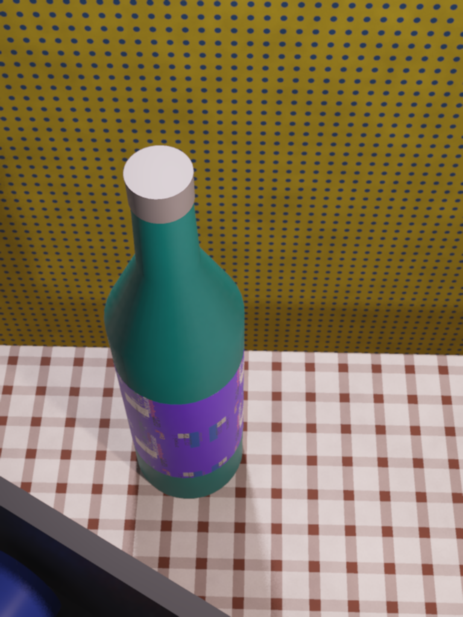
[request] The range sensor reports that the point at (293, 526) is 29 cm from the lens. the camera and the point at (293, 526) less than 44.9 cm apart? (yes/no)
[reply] Yes
